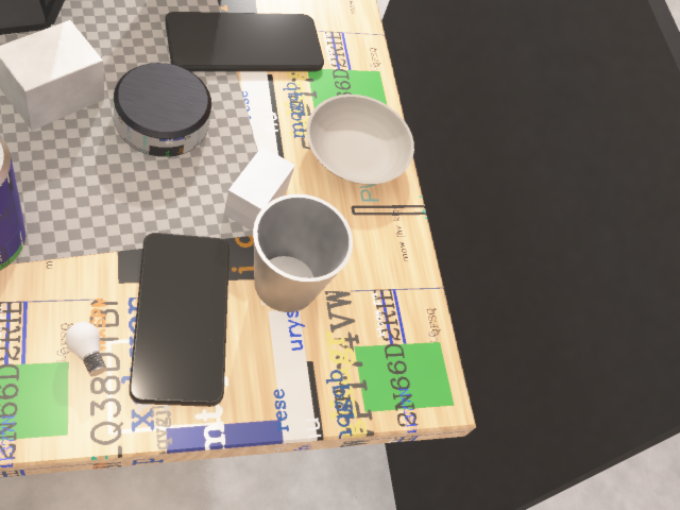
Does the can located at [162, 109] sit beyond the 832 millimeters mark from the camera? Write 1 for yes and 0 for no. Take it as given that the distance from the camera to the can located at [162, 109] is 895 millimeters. 1
